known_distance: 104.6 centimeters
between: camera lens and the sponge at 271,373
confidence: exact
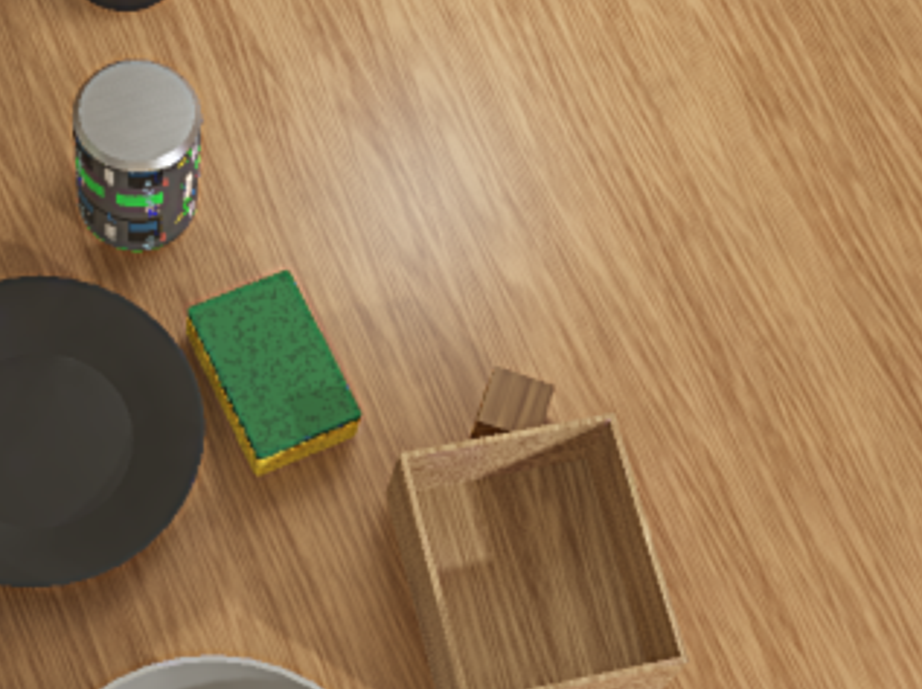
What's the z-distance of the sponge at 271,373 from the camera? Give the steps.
Distance from the camera ≈ 104.6 cm (as stated)
Answer: 104.6 cm
